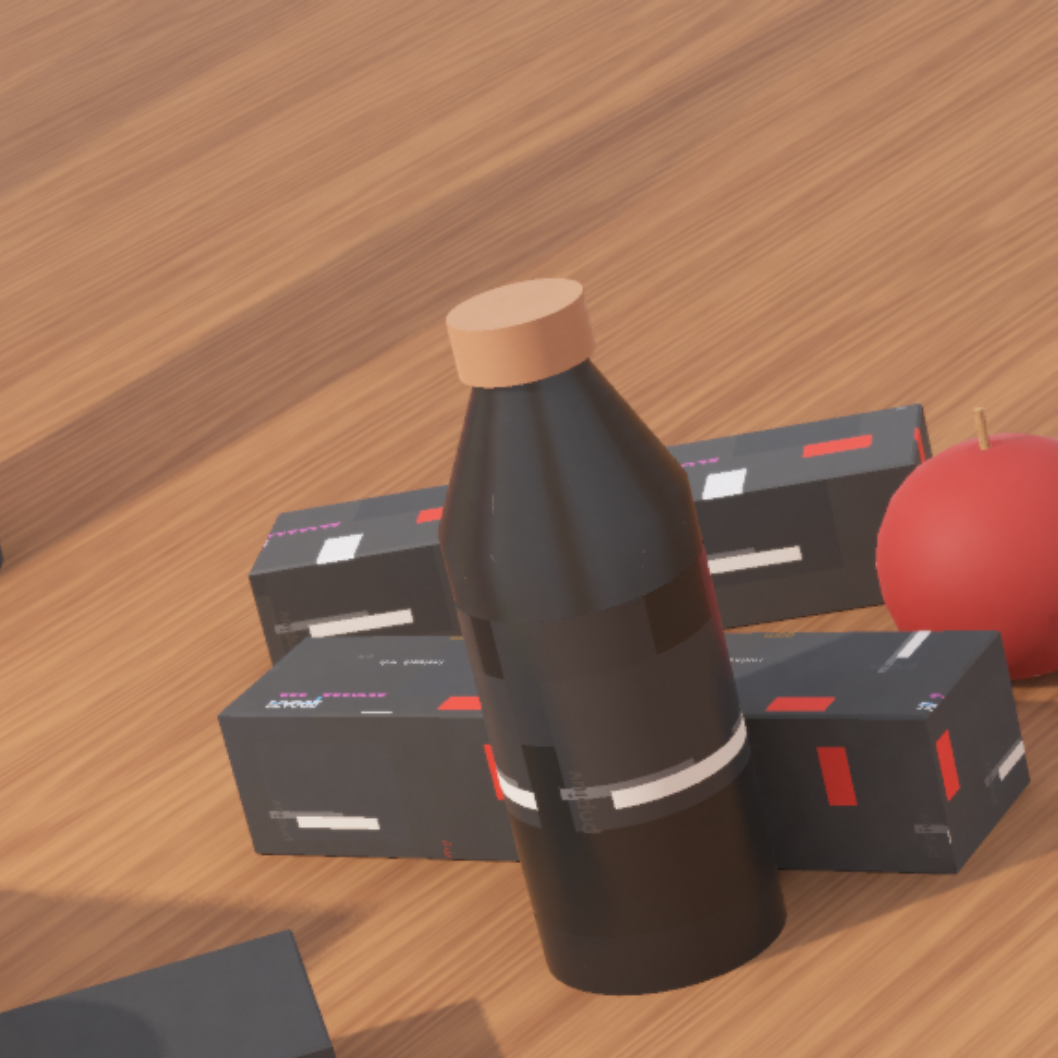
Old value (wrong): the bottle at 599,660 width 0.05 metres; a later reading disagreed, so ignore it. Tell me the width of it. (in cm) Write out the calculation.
Depth ≈ 87.1 cm
Endpoints: (470, 666), (717, 607)
Size in pixels = √((717 − 470)² + (666 − 607)²) = 254 px
Focal length ≈ 4000 px
Actual size = depth × size in pixels ÷ focal length = 87.1 × 254 ÷ 4000 = 5.5 cm
